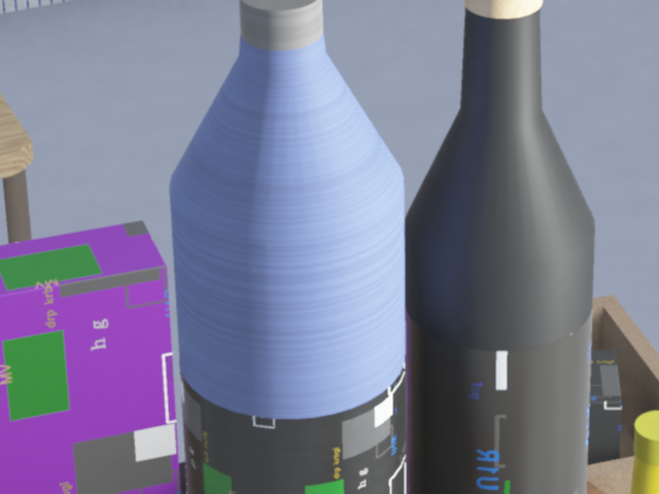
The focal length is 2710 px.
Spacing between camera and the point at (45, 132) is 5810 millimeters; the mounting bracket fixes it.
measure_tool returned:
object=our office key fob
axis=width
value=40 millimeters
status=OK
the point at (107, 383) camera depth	2397 millimeters
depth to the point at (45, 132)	5810 millimeters
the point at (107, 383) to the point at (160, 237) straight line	3031 millimeters
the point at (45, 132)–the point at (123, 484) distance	3412 millimeters
